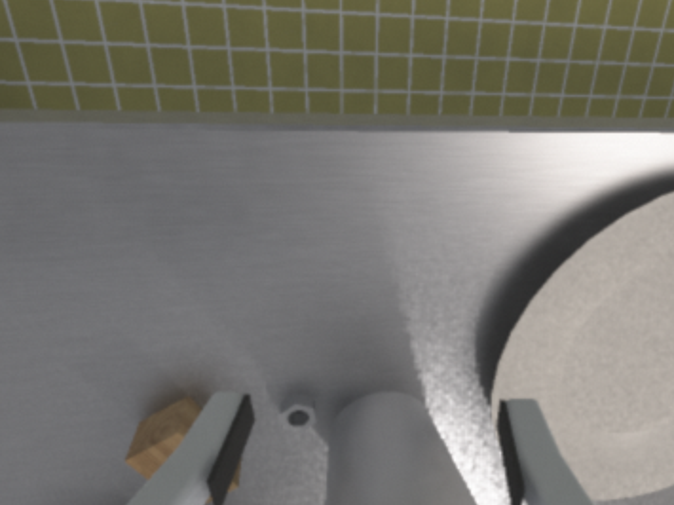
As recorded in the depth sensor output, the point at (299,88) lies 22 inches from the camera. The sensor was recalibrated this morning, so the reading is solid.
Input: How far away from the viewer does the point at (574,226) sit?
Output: About 6.1 inches
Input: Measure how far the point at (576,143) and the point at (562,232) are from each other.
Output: About 1.2 inches
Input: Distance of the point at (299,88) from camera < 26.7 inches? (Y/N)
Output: Y
